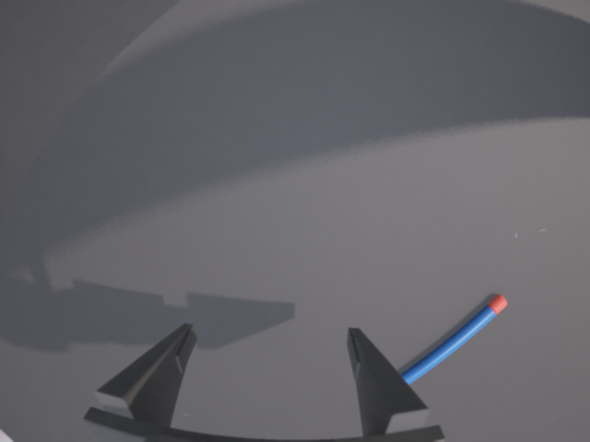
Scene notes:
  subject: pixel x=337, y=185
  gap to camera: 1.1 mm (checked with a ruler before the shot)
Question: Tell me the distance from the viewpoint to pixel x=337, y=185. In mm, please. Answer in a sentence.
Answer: It looks closer to 127 mm, so I'd double-check that 1.1 mm.

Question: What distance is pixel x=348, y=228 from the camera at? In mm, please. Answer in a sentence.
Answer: I'd say 132 mm.

